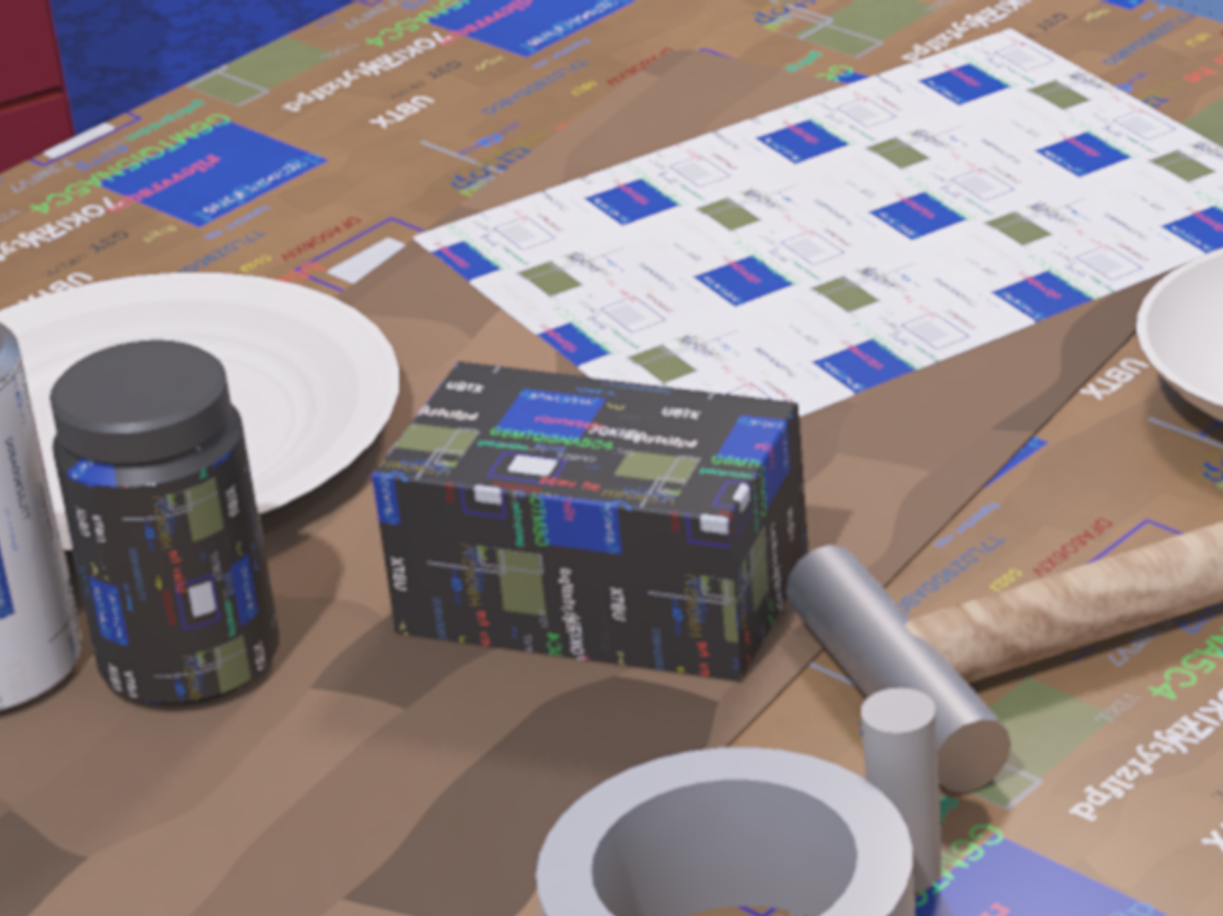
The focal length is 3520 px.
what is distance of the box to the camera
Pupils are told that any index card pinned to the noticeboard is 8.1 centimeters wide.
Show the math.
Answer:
Actual span ~ 9.5 cm
Edges: (572, 657), (606, 380)
Apparent span = sqrt((606 - 572)**2 + (657 - 380)**2) = 279 px
Depth = focal length * actual span / apparent span = 3520 * 9.5 / 279 = 119.9 cm
